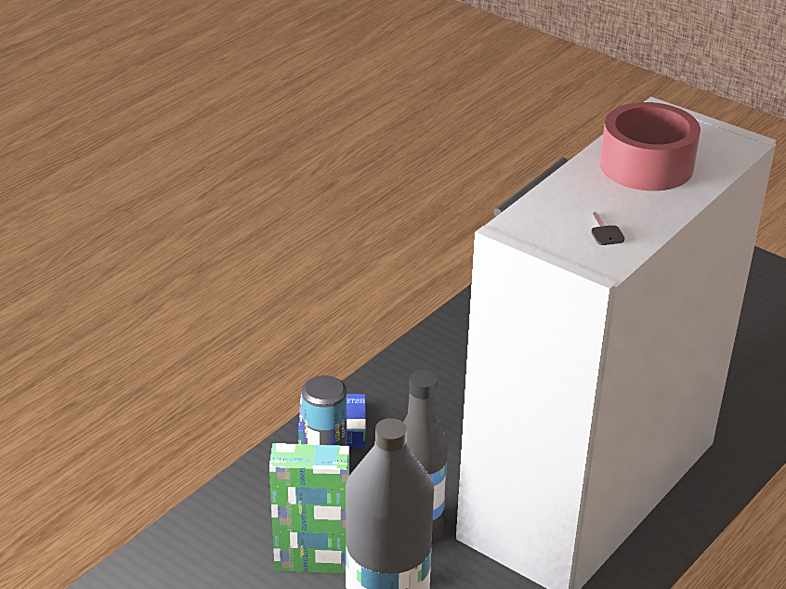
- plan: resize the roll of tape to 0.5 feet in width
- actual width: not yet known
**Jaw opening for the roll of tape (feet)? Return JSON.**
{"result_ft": 0.3}

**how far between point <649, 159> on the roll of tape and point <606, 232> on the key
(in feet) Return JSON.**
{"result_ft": 0.3}

